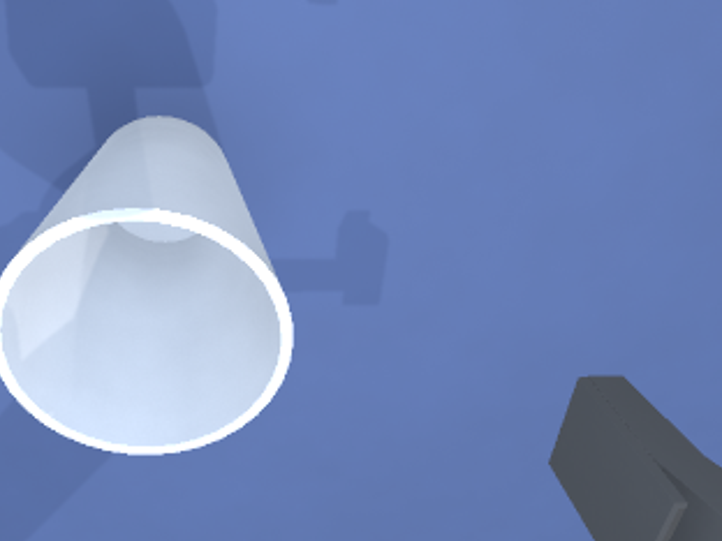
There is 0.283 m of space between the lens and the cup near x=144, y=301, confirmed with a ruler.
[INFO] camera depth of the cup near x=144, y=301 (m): 0.283
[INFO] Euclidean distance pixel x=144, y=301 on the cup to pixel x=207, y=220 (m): 0.114
